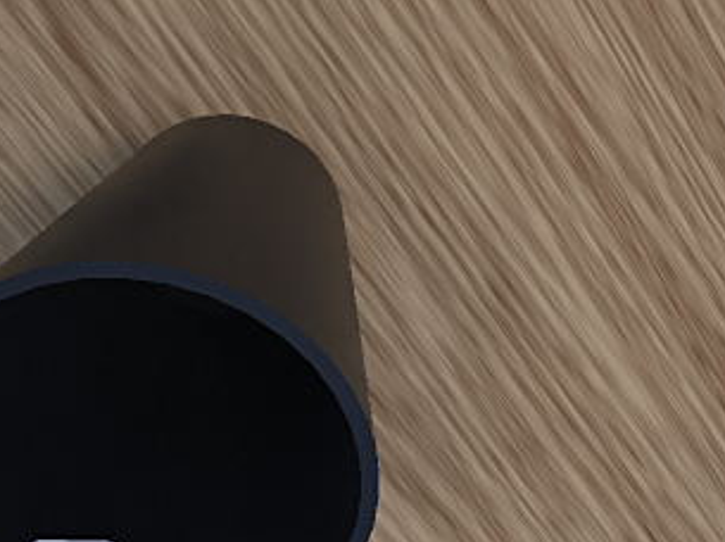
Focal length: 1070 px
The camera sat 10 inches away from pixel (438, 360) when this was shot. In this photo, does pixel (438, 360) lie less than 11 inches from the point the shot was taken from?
yes
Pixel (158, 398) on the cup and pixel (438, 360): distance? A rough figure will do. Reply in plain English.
Between pixel (158, 398) on the cup and pixel (438, 360), the distance is 3 inches.
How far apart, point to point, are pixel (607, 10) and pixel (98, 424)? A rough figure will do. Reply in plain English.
The distance from pixel (607, 10) to pixel (98, 424) is 5 inches.
